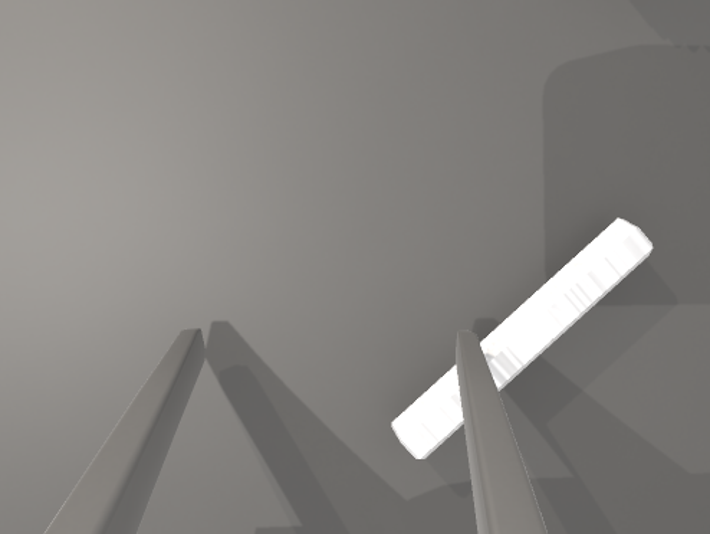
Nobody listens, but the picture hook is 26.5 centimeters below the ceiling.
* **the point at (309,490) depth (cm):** 10.5
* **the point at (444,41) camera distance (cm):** 9.7
